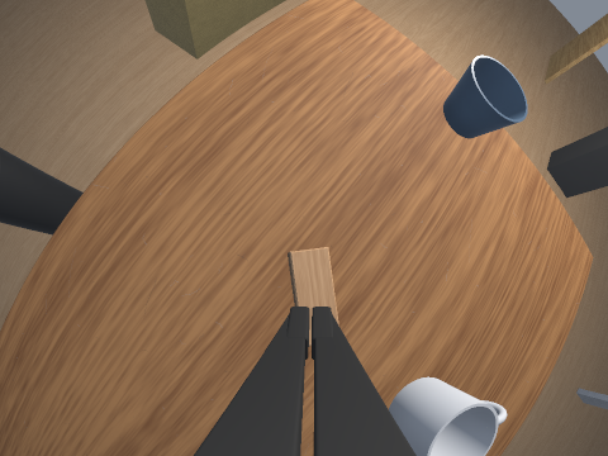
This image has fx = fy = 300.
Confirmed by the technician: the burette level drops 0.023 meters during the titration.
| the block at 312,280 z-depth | 0.24 meters. |
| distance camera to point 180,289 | 0.24 meters. |
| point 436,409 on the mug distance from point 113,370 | 0.29 meters. |
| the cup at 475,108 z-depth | 0.25 meters. |
